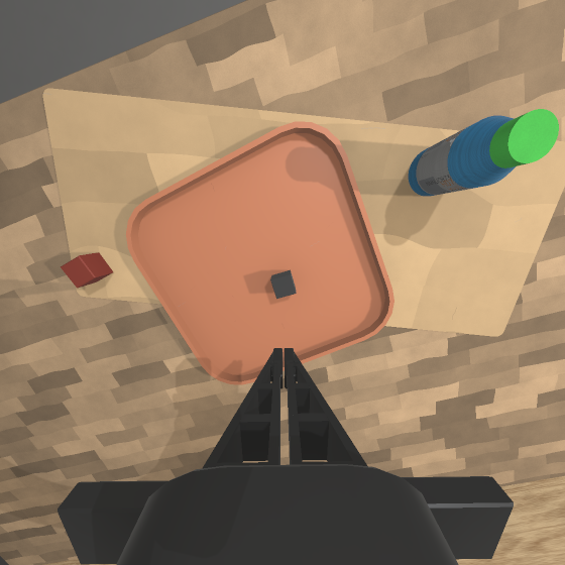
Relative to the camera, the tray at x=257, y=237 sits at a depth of 25 cm.
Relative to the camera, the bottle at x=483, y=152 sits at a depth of 15 cm.
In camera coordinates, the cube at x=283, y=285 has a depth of 24 cm.
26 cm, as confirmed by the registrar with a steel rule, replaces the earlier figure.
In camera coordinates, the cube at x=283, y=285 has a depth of 26 cm.
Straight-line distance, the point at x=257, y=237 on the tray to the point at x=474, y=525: 26 cm.
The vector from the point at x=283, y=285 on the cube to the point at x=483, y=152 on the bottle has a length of 21 cm.
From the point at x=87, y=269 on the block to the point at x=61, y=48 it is 113 cm.
